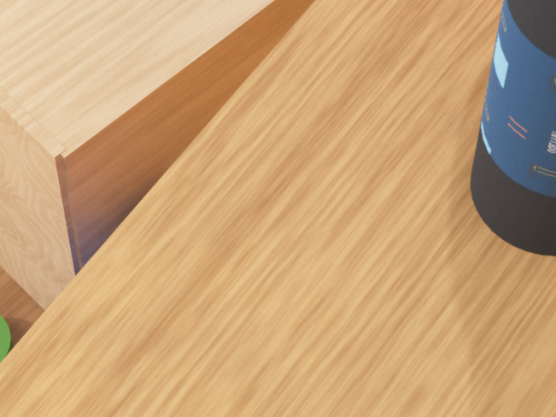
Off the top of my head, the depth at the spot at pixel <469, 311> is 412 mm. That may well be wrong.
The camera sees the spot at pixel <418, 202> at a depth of 686 mm.
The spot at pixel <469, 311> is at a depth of 662 mm.
